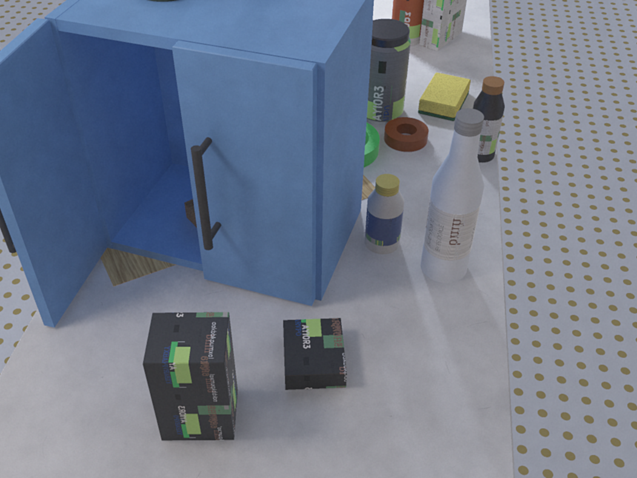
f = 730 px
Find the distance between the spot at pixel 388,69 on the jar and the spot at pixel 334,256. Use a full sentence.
In the real scene, the spot at pixel 388,69 on the jar and the spot at pixel 334,256 are separated by 360 mm, point to point.
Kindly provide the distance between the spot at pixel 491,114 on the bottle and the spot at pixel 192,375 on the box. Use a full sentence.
Measured in 3D, the distance from the spot at pixel 491,114 on the bottle to the spot at pixel 192,375 on the box is 612 mm.
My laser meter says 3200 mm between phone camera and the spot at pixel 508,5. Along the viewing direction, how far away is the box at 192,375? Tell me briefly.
The box at 192,375 sits 657 mm from the camera.
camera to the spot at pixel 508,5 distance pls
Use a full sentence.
The camera sees the spot at pixel 508,5 at a depth of 3200 mm.
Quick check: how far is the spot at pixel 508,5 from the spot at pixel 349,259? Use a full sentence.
The direct distance between the spot at pixel 508,5 and the spot at pixel 349,259 works out to 2622 mm.
